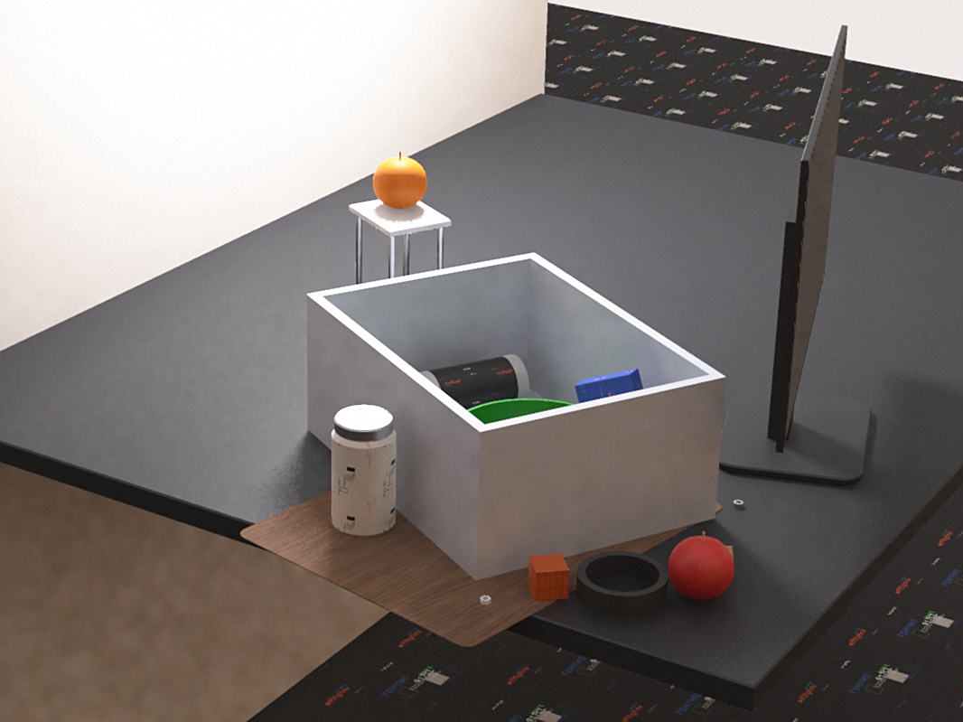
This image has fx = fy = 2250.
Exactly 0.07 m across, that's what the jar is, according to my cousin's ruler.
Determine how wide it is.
0.07 m
